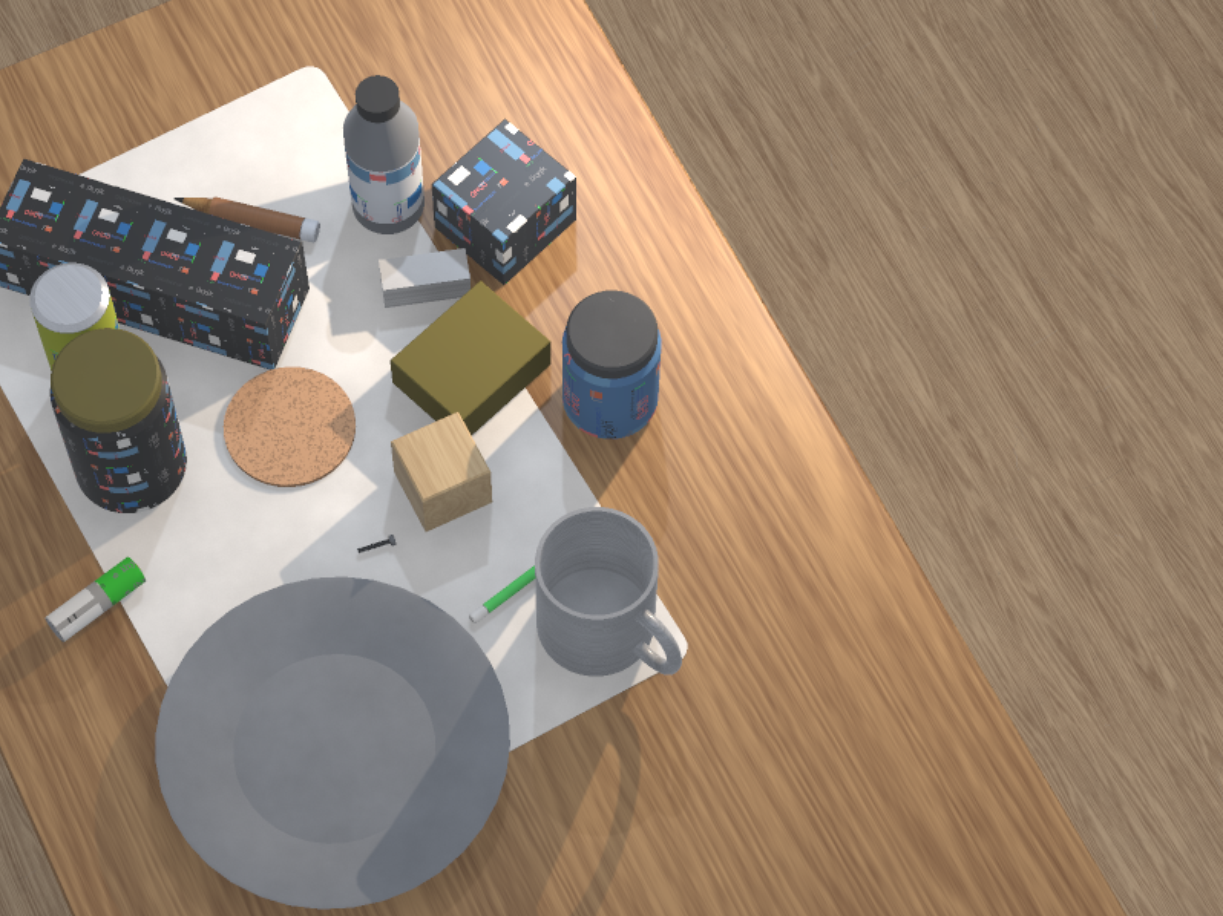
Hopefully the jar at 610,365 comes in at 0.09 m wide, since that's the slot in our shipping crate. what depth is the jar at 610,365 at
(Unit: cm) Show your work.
Real size ≈ 6.5 cm
Edge pixels: (563, 365), (659, 365)
Size in the image = 659 - 563 = 96 px
Focal length ≈ 3070 px
Depth = focal length · real size / size in the image = 3070 · 6.5 / 96 = 207.9 cm
